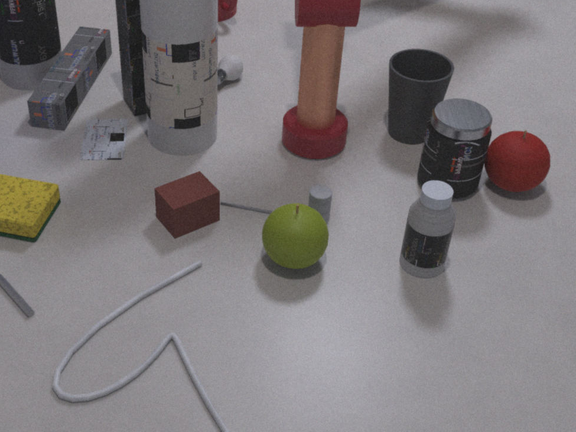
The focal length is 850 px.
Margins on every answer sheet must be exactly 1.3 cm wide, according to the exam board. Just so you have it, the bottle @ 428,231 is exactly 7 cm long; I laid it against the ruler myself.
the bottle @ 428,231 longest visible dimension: 7 cm.
